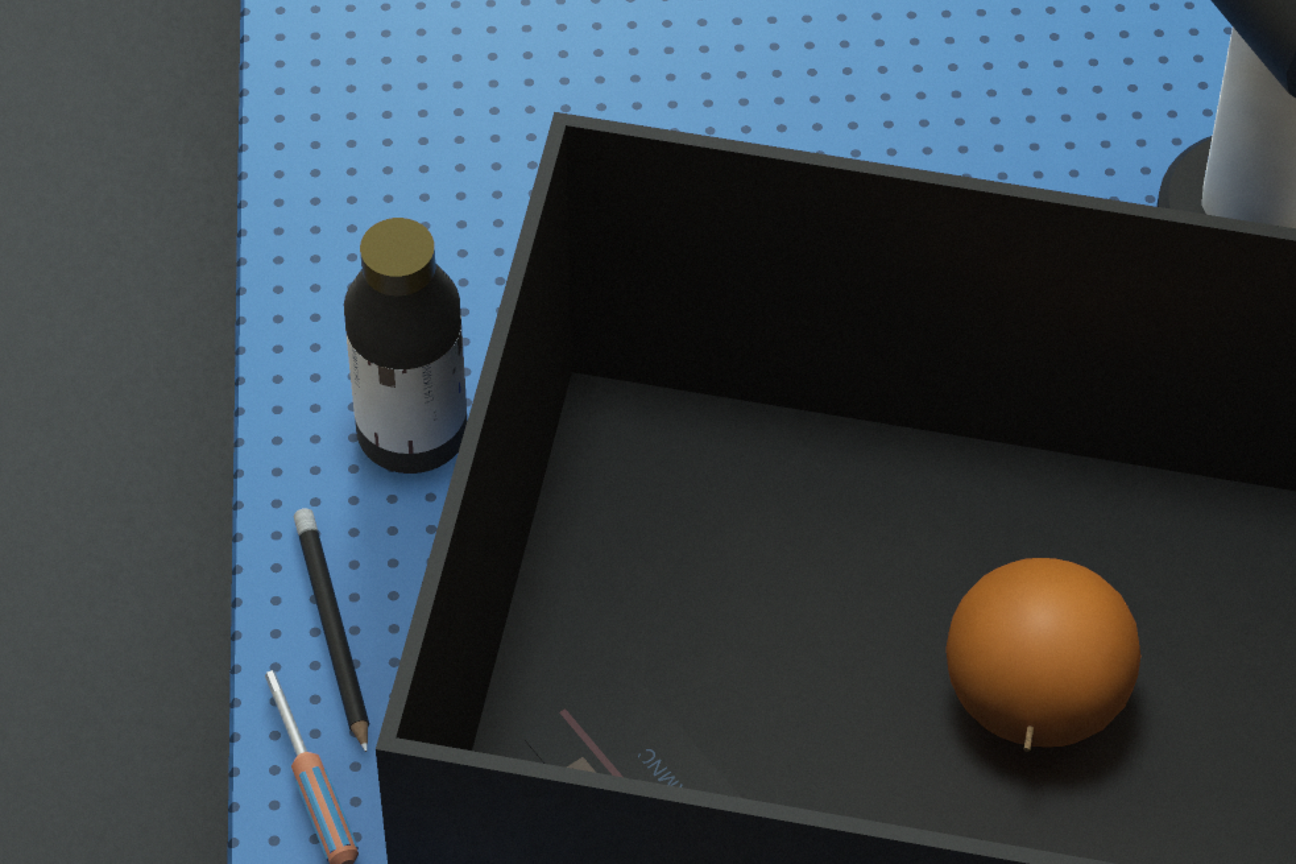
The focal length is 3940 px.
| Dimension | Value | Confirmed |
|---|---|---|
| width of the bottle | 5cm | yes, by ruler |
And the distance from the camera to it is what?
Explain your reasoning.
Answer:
True size = 5.0 cm (given)
Opposite edges: (348, 349), (462, 341)
Size in pixels = √((462 - 348)² + (349 - 341)²) = 114 px
Distance = focal length × true size / size in pixels = 3940 × 5.0 / 114 = 172.8 cm
